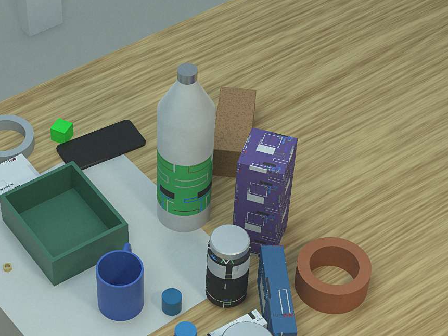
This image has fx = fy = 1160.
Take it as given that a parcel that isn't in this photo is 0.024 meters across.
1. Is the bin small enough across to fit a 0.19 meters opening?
yes
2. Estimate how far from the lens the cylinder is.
about 1.74 meters
